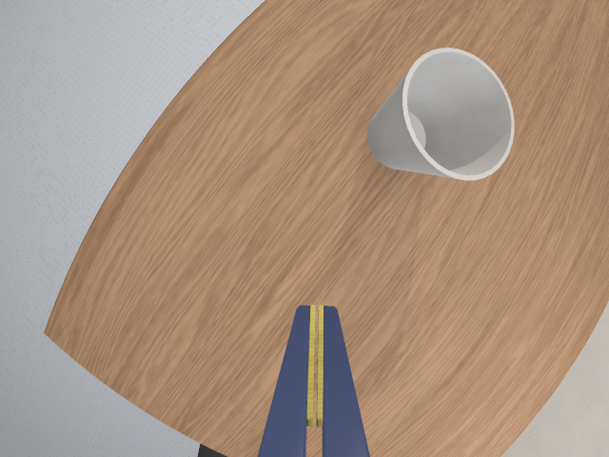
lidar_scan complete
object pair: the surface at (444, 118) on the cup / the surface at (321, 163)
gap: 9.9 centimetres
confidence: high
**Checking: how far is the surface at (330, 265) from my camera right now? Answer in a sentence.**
The depth is 24.5 centimetres.

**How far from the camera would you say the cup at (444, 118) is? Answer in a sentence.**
That's 20.8 centimetres.

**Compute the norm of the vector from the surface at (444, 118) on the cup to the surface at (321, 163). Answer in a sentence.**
It comes to 9.9 centimetres.

